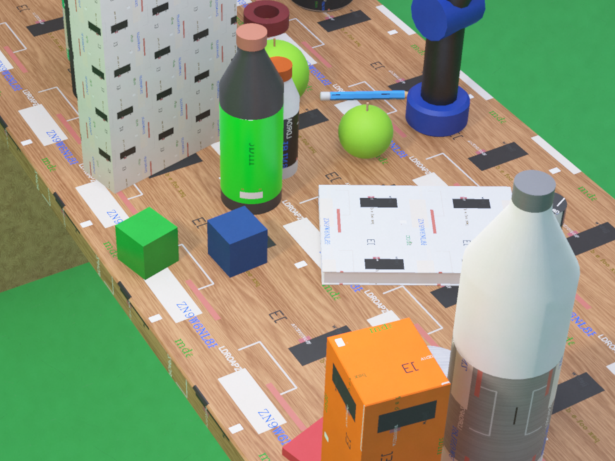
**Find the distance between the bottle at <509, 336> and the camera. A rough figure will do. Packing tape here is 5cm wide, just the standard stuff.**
105cm.

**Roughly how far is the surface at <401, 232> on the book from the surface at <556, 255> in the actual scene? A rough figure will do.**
41cm.

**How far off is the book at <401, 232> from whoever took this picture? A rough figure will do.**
142cm.

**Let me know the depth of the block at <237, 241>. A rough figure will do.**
136cm.

